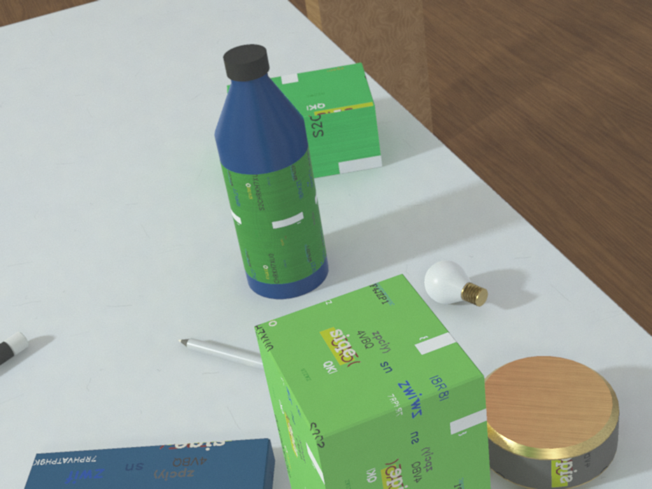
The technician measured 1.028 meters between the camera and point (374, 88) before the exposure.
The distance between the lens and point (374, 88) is 1.028 meters.
